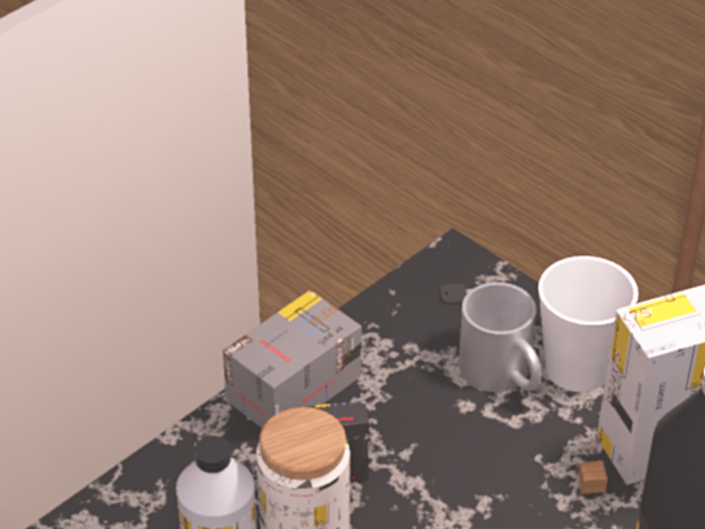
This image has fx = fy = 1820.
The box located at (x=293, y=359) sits 1.69 m from the camera.
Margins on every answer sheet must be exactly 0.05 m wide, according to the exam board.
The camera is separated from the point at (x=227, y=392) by 1.74 m.
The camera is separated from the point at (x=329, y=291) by 2.94 m.
